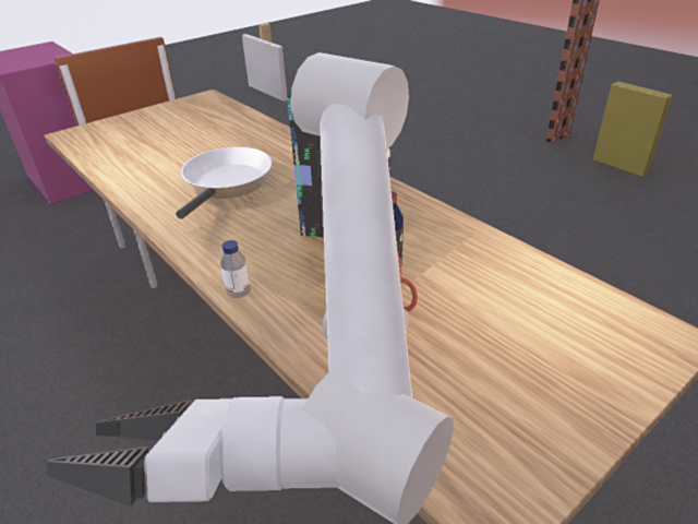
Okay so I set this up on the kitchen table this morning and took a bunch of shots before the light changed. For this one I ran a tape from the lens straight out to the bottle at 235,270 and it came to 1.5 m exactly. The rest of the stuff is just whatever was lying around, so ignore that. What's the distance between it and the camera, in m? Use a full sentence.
Relative to the camera, the bottle at 235,270 sits at a depth of 1.5 m.
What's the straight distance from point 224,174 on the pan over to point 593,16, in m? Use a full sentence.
A straight line from point 224,174 on the pan to point 593,16 would be 3.43 m long.
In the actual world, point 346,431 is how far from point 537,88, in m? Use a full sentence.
Taking depth into account, point 346,431 and point 537,88 are 5.8 m apart.
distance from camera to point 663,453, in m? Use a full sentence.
The distance from the camera to point 663,453 is 2.24 m.
